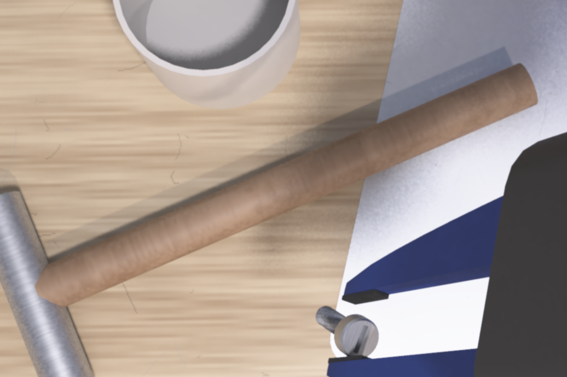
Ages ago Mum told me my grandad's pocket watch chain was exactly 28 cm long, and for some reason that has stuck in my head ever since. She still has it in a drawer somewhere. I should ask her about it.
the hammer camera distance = 58 cm
